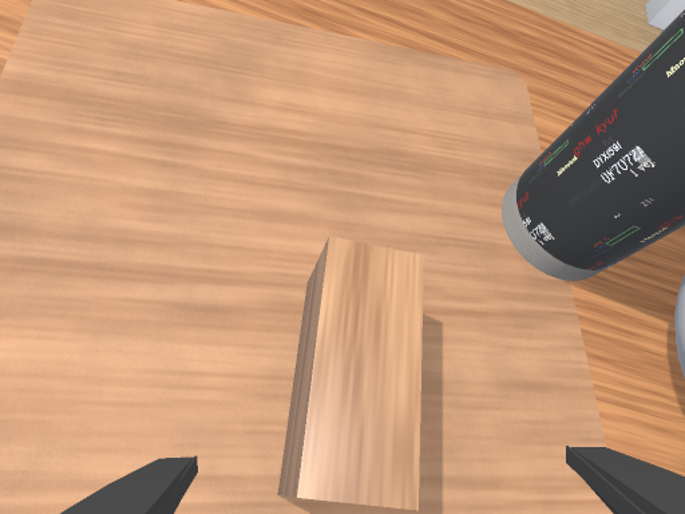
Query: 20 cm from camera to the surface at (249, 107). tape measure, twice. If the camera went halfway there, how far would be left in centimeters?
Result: 10
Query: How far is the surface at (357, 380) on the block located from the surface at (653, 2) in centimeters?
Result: 153.6
